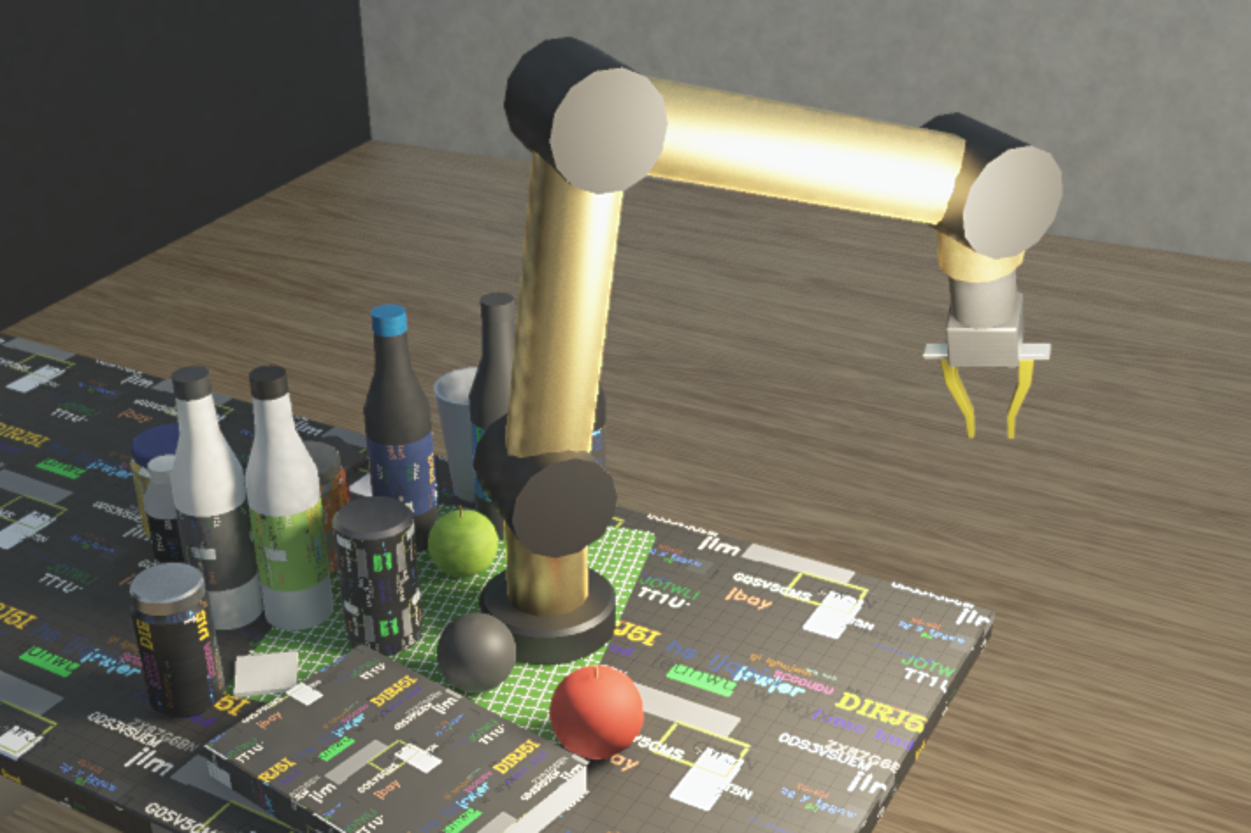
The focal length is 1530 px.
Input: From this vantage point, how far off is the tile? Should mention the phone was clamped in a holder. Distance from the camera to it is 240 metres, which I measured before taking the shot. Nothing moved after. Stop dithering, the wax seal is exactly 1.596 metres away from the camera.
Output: Roughly 1.261 metres. The 240 metres figure must have the wrong number or unit.
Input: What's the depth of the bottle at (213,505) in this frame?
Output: The depth is 1.261 metres.
